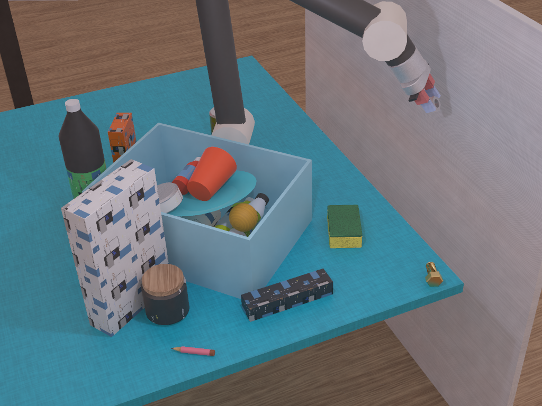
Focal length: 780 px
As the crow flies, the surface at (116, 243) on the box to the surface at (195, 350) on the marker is 0.26 m.
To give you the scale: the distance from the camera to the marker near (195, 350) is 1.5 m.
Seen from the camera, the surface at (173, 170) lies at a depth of 1.93 m.
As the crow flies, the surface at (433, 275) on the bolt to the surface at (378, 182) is 0.76 m.
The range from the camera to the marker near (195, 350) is 1.5 m.
